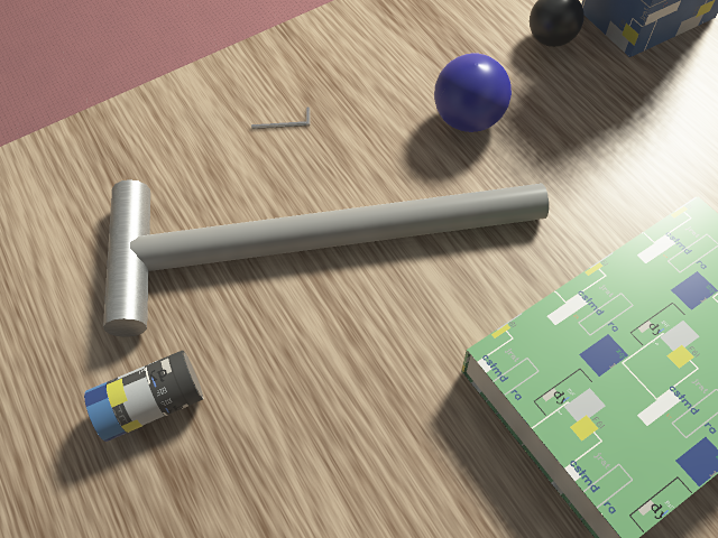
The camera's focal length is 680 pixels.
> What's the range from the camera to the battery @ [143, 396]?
approximately 39.7 cm
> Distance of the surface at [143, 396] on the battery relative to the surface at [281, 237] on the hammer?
approximately 13.5 cm
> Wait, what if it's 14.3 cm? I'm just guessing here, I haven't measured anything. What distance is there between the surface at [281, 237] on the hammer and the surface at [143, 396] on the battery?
approximately 13.5 cm
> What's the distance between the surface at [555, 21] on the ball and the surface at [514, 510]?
approximately 36.9 cm
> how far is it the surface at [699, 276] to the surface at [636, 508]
approximately 15 cm
